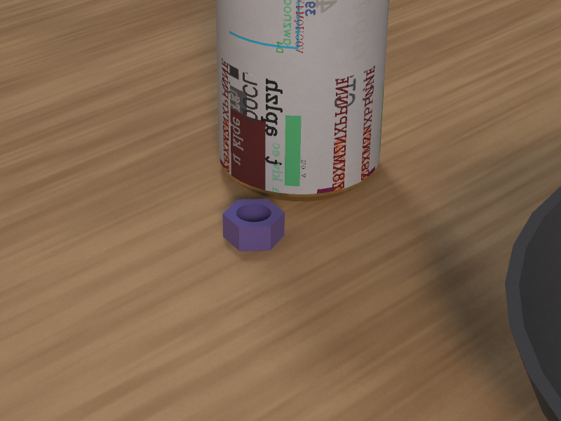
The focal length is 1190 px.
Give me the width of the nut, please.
1.8cm.

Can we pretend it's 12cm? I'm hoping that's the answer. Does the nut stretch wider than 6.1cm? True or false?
False.

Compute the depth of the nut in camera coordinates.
35cm.

